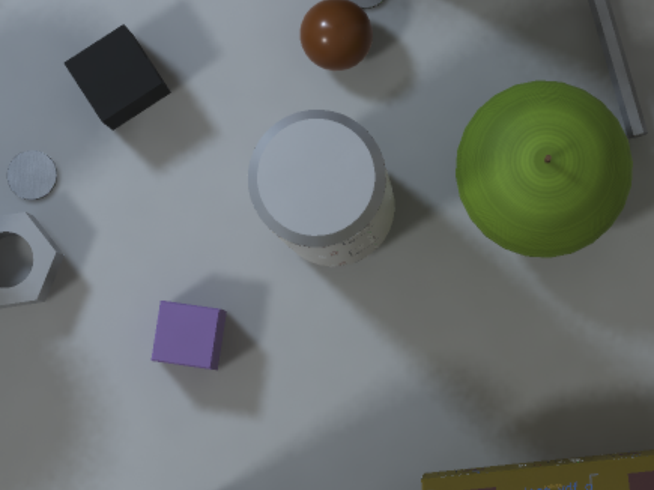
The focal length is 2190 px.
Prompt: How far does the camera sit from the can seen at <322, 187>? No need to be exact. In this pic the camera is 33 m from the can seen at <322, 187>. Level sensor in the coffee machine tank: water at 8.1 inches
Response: About 33 inches, going by the photo. Is 33 m a typo?

